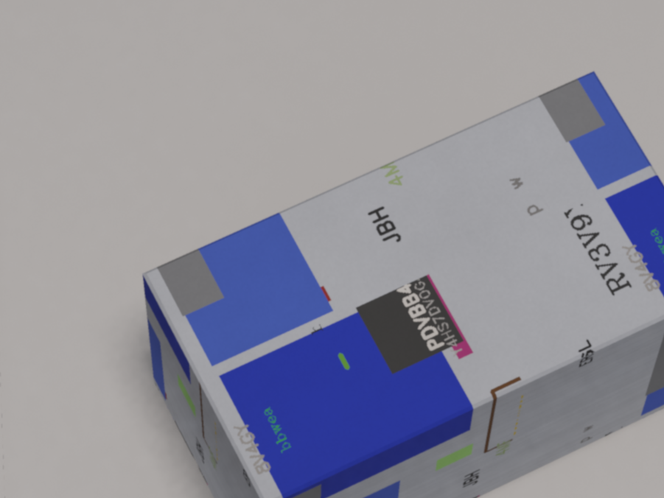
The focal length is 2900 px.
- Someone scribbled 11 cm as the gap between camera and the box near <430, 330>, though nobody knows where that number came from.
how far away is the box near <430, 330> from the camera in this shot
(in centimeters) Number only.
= 68.9
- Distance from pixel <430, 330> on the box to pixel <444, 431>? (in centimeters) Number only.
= 2.4
